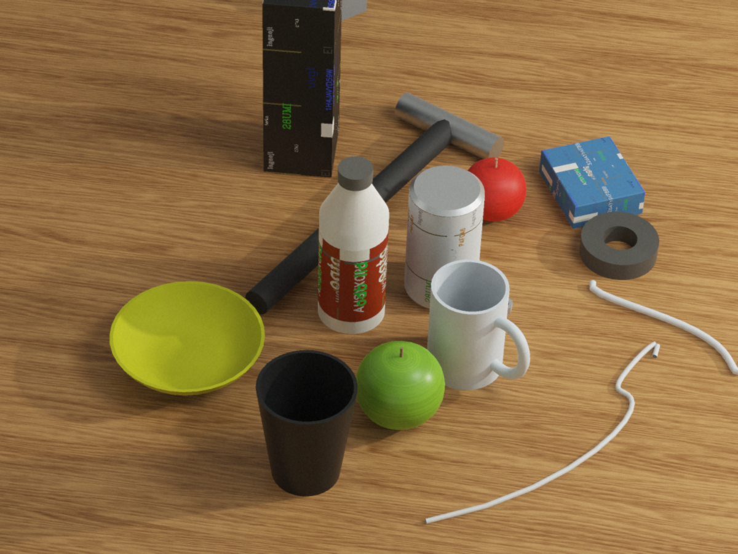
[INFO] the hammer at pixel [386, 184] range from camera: 7 feet.
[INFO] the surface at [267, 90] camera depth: 7 feet.
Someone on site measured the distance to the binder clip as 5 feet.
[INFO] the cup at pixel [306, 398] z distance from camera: 6 feet.
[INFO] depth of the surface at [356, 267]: 7 feet.
